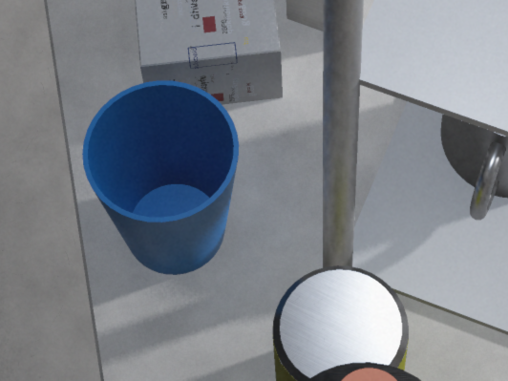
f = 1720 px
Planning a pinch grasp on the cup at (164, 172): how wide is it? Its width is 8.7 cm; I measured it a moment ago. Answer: 8.7 cm
